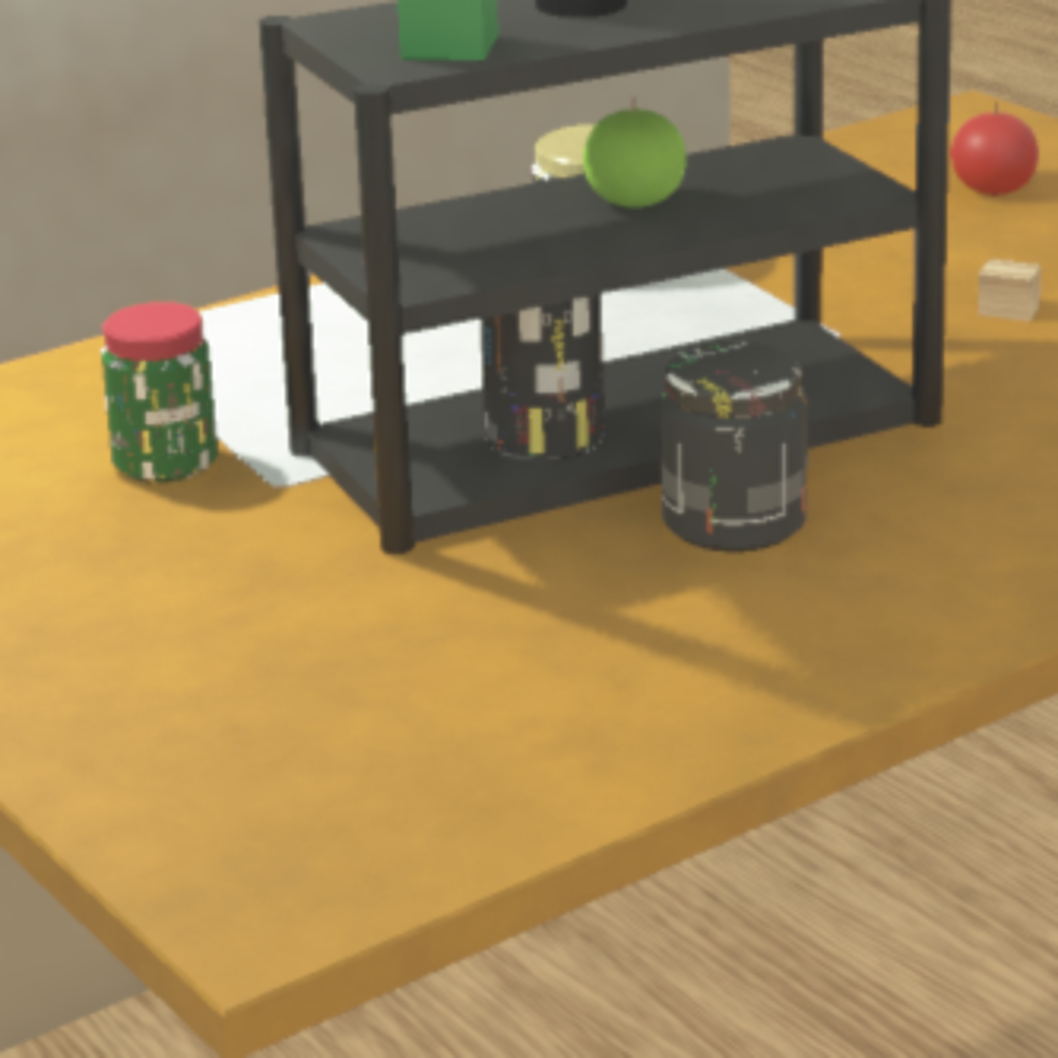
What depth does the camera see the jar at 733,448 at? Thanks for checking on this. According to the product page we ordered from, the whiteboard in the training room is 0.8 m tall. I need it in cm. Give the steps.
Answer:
Real size ≈ 8.1 cm
Edges: (663, 446), (806, 446)
Size in the image = 806 - 663 = 143 px
Focal length ≈ 2910 px
Distance = focal length * real size / size in the image = 2910 * 8.1 / 143 = 164.8 cm
